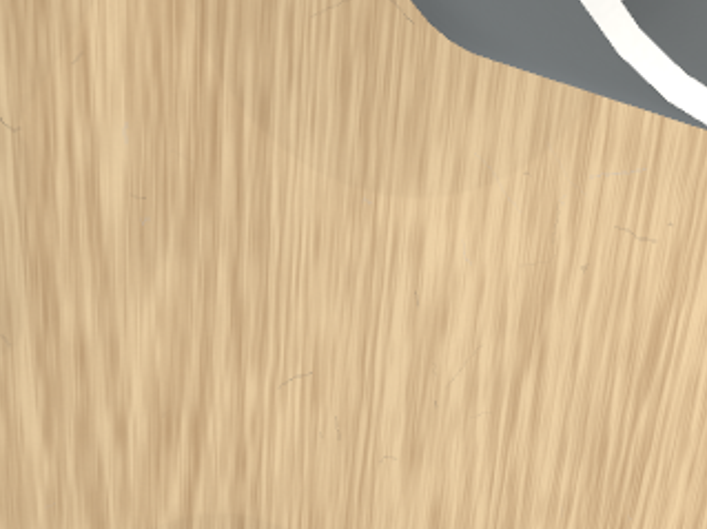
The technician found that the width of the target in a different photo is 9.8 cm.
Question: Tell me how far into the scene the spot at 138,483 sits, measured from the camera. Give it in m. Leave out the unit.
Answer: 0.159

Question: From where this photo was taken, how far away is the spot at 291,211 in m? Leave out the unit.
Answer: 0.155

